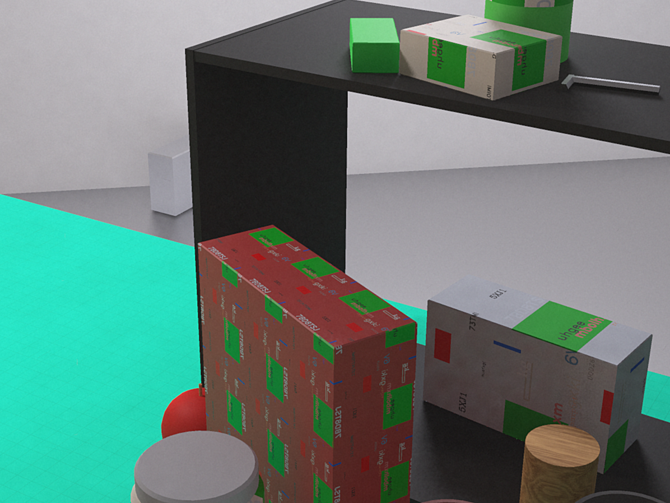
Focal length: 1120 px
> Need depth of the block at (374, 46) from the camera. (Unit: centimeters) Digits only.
73.2
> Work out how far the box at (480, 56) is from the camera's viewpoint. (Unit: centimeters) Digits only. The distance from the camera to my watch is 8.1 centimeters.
68.3
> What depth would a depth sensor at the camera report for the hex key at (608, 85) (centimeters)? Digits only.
70.8
